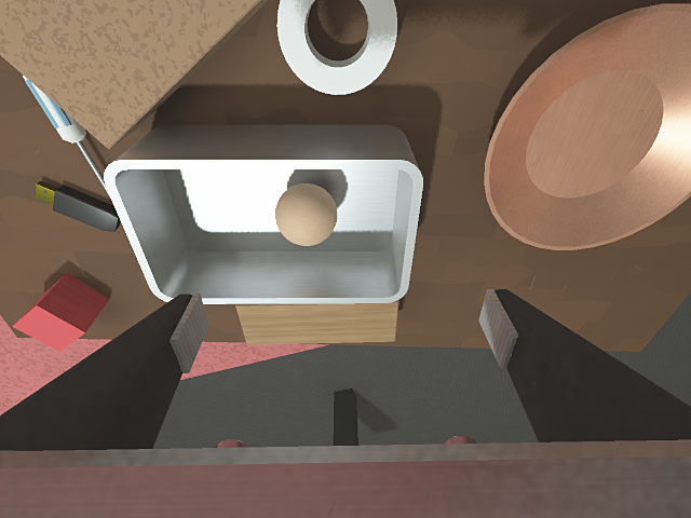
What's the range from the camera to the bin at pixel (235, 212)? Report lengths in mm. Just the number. 256
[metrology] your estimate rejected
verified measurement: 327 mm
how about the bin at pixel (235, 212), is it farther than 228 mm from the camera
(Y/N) Y
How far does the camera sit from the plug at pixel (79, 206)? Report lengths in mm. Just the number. 314
